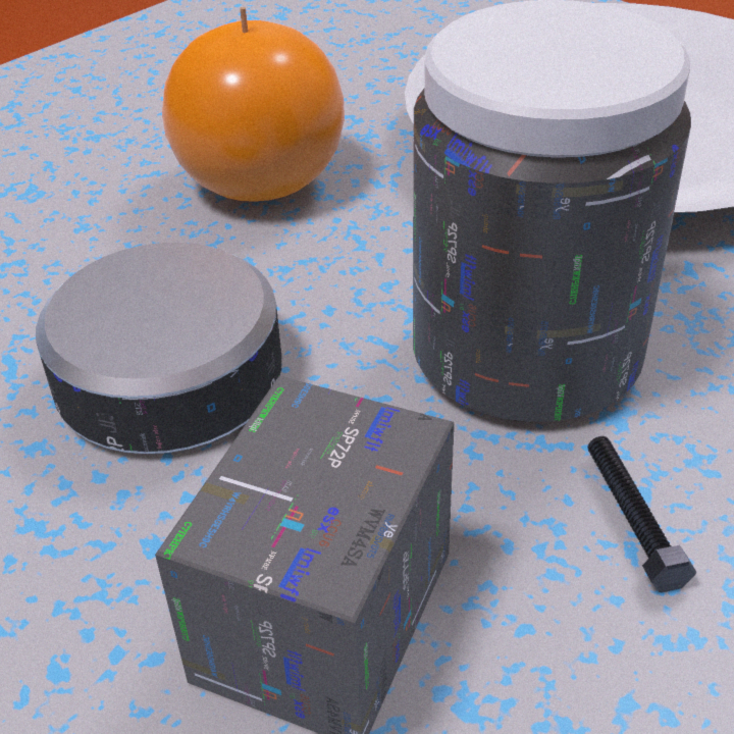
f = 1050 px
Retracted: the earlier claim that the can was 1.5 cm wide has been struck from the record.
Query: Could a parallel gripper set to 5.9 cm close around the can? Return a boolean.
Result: false
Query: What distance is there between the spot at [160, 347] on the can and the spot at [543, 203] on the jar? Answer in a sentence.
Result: Taking depth into account, the spot at [160, 347] on the can and the spot at [543, 203] on the jar are 13.5 cm apart.
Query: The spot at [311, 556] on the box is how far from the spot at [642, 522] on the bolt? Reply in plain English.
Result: Straight-line distance, the spot at [642, 522] on the bolt to the spot at [311, 556] on the box: 11.9 cm.
